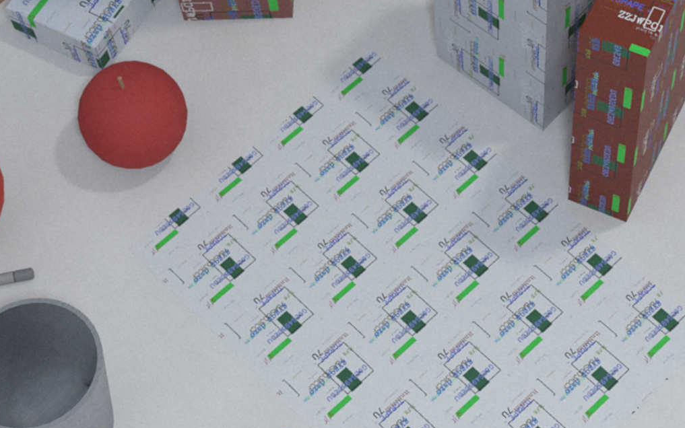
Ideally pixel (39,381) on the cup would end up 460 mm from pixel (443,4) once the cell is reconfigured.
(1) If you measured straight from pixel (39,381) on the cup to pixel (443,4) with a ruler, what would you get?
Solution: Approximately 338 mm.
